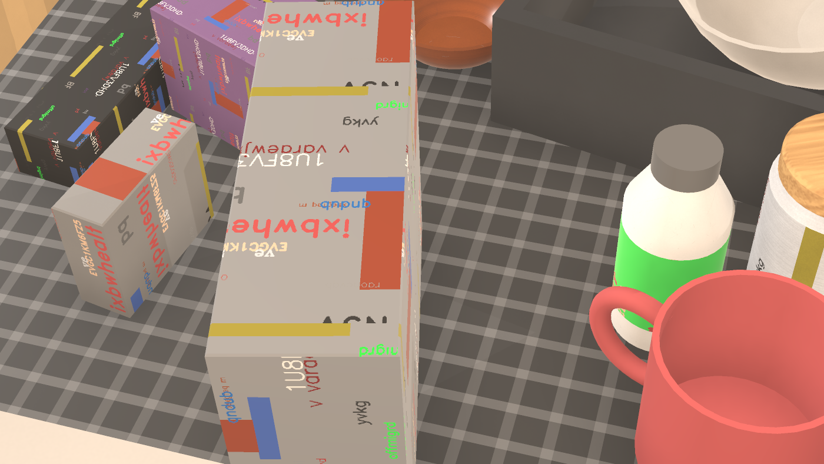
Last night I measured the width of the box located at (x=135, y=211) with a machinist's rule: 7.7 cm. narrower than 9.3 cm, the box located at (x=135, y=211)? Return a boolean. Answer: true
